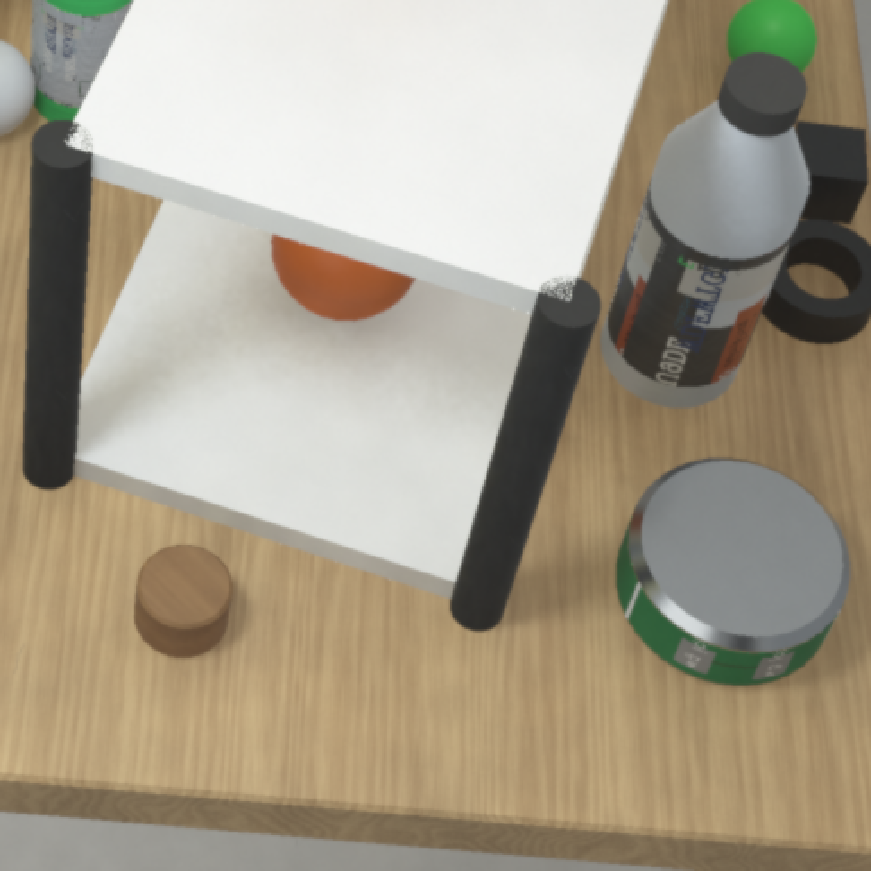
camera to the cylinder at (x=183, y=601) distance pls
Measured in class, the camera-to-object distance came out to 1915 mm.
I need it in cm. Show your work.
Depth ≈ 191.5 cm (given)
So the depth is 191.5 cm.
